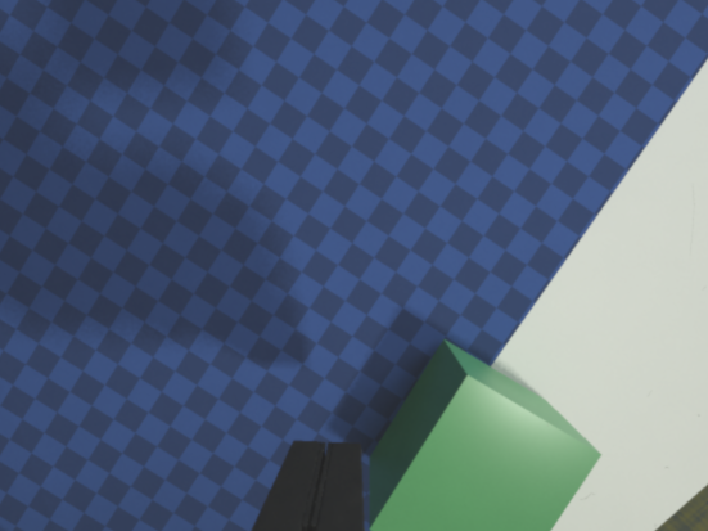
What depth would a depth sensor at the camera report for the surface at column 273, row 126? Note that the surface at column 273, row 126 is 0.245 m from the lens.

0.245 m.

